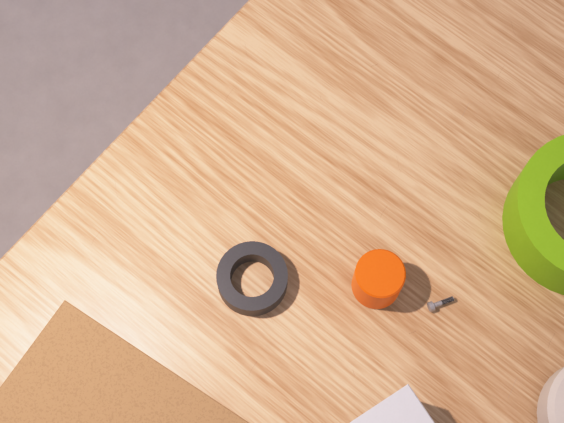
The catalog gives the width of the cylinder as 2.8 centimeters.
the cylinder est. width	2.8 centimeters
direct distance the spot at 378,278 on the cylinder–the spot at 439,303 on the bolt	4.6 centimeters
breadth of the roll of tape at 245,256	4.1 centimeters
